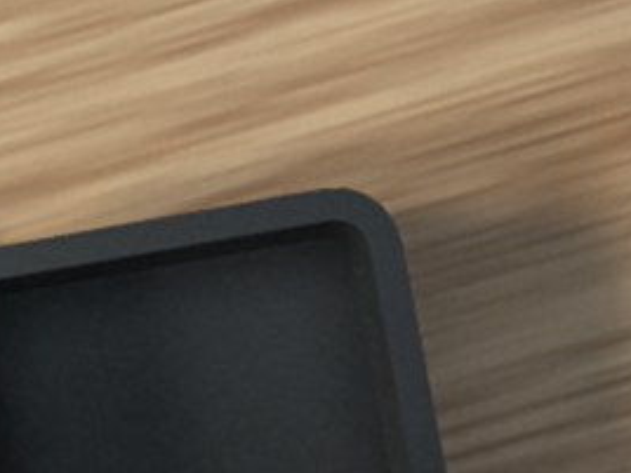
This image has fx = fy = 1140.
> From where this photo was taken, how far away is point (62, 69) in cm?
The z-distance from the camera to point (62, 69) is 24.9 centimeters.
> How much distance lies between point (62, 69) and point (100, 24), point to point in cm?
In the real scene, point (62, 69) and point (100, 24) are separated by 1.3 centimeters, point to point.
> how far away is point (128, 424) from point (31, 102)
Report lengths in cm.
Measured point to point, point (31, 102) and point (128, 424) are 7.4 centimeters apart.
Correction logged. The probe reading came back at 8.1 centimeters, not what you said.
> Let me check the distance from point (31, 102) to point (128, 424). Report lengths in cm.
A straight line from point (31, 102) to point (128, 424) would be 8.1 centimeters long.
